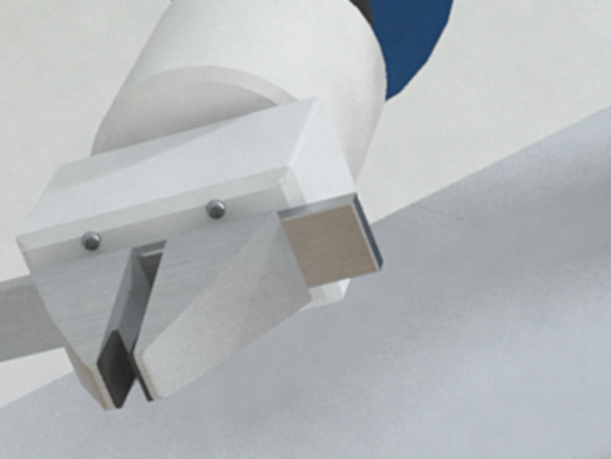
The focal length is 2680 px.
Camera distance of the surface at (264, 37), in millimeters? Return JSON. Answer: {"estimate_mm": 708}
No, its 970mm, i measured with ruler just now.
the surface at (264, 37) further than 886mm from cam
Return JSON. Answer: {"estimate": true}
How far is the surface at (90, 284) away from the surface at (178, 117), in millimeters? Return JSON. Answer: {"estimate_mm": 92}
